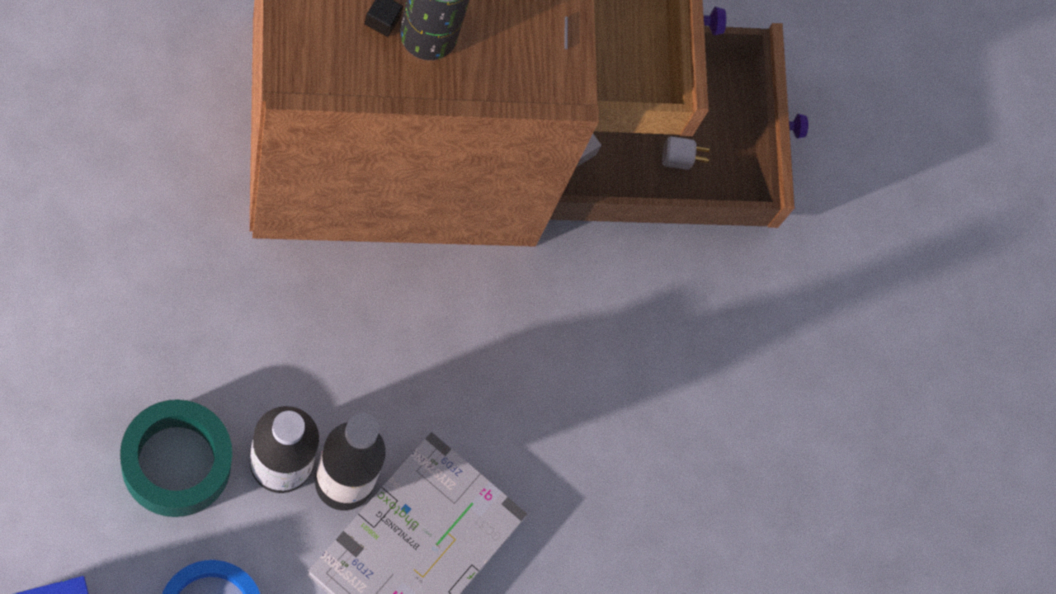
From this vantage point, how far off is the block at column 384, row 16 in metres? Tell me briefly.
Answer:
Looks like 1.87 metres.
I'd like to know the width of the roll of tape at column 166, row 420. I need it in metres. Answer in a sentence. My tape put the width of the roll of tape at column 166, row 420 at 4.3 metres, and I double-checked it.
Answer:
It looks closer to 0.11 metres, so I'd double-check that 4.3 metres.
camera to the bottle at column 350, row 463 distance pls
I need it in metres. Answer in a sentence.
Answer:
It's about 1.96 metres away.
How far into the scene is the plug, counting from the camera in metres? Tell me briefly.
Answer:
Approximately 2.24 metres.
